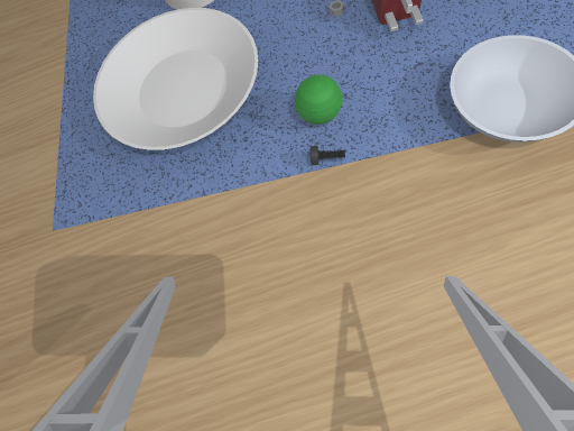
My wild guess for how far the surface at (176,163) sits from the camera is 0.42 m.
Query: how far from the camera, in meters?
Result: 0.32 m
